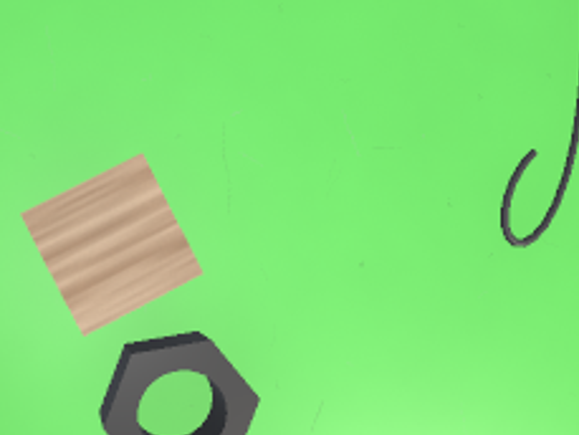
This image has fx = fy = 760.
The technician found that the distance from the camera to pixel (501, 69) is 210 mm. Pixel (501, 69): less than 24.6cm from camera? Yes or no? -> Yes
